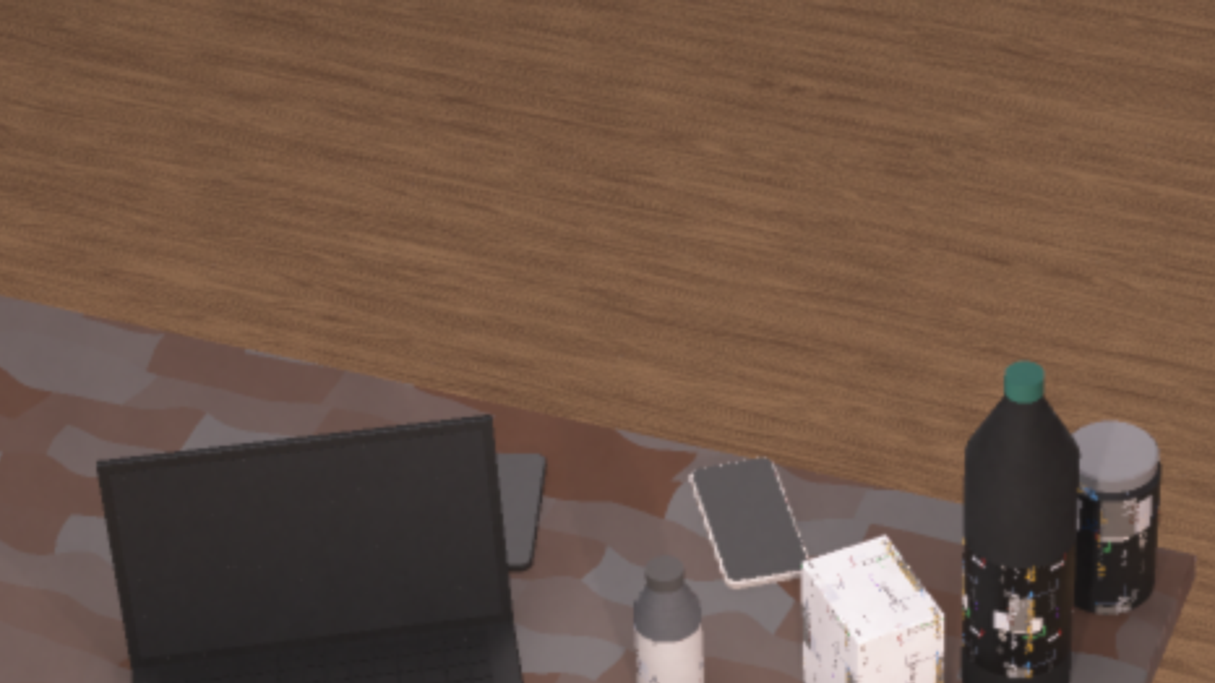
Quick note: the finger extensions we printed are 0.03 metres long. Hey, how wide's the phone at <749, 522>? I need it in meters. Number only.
0.07

